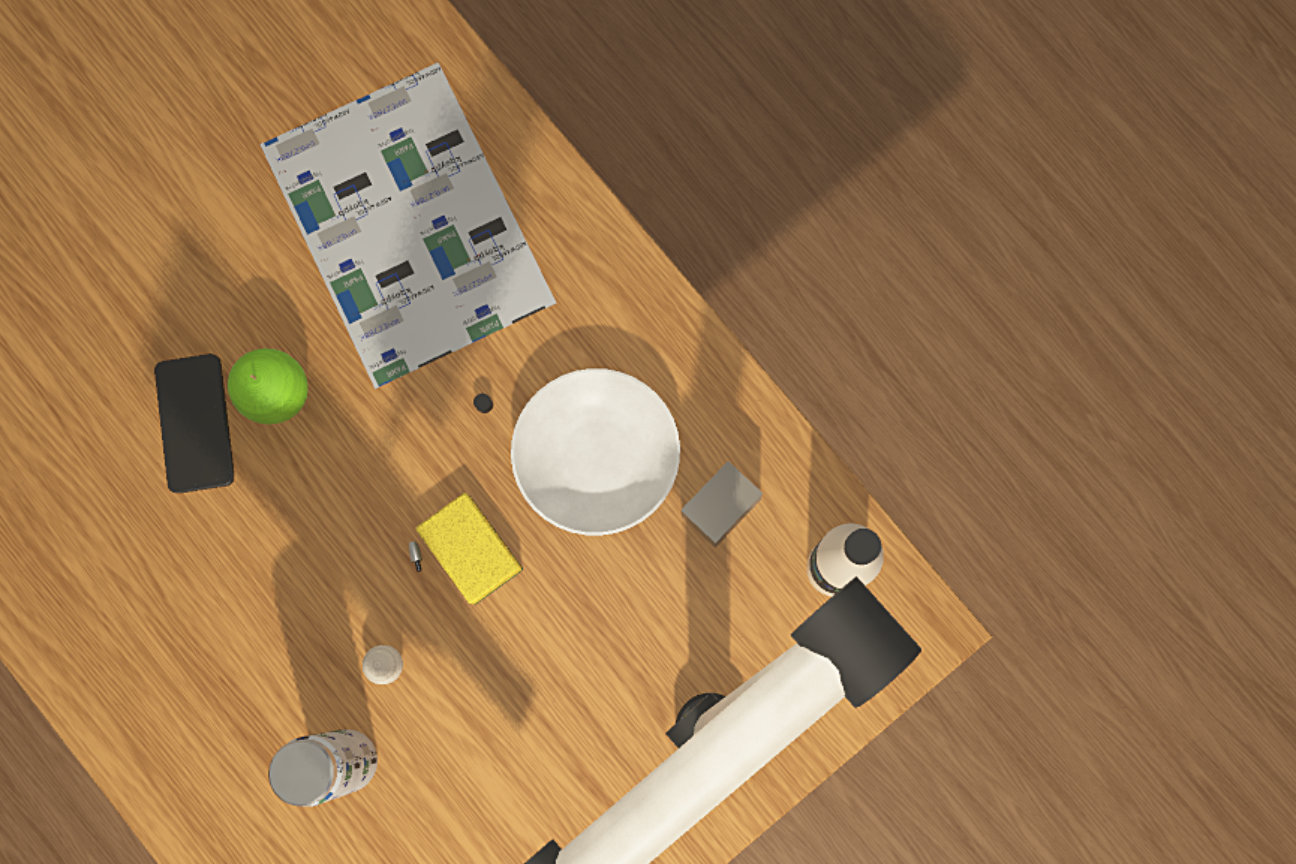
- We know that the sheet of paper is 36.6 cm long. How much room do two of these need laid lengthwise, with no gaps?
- Going by the figure you gave, it's 73.2 cm.
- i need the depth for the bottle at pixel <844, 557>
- Along the camera's viewing axis, the bottle at pixel <844, 557> is 132.1 cm out.
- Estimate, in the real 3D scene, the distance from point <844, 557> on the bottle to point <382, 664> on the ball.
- Measured in 3D, the distance from point <844, 557> on the bottle to point <382, 664> on the ball is 59.3 cm.
